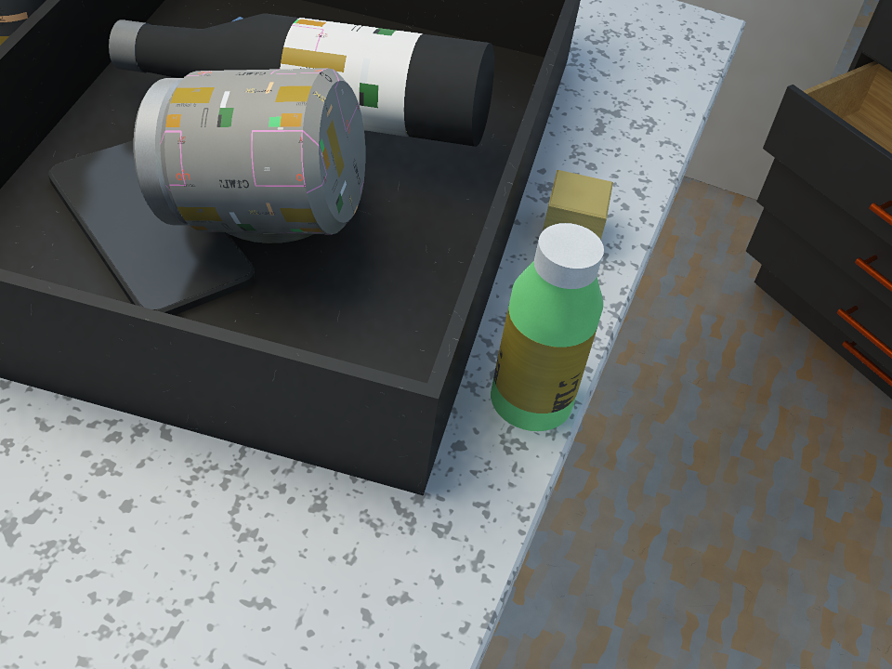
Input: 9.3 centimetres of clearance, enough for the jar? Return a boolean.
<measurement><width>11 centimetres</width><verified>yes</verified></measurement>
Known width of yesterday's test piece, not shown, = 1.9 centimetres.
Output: False
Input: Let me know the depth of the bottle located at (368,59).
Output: The bottle located at (368,59) sits 84.1 centimetres from the camera.
